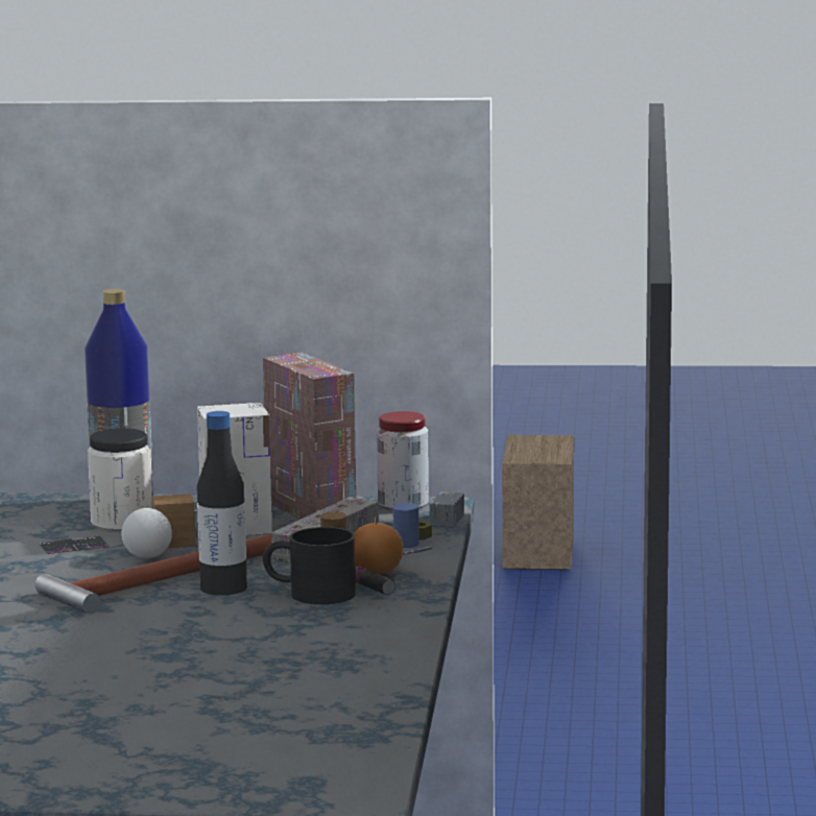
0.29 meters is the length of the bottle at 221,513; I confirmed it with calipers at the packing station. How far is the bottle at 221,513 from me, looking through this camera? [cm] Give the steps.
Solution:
Real size = 29.0 cm (your figure)
Endpoints: (218, 411), (223, 594)
Size in the image = sqrt((223 - 218)^2 + (594 - 411)^2) = 183 px
Focal length: about 2790 px
Depth = focal length * real size / size in the image = 2790 * 29.0 / 183 = 442.1 cm
